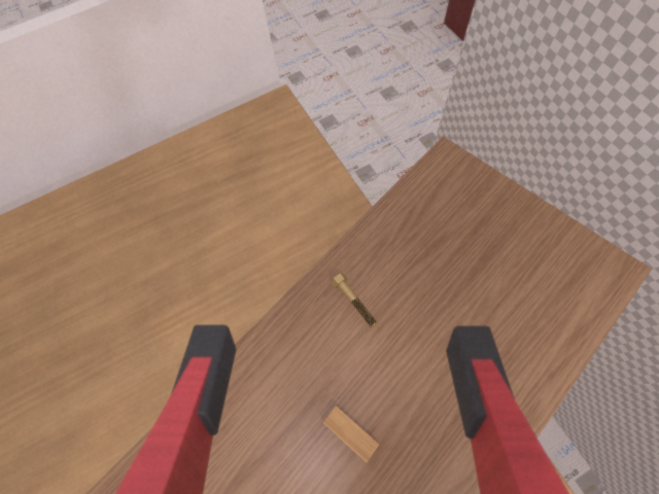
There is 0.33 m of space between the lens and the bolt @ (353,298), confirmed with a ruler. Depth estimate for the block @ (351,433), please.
0.29 m
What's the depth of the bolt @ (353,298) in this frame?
0.33 m
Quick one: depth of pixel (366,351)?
0.322 m
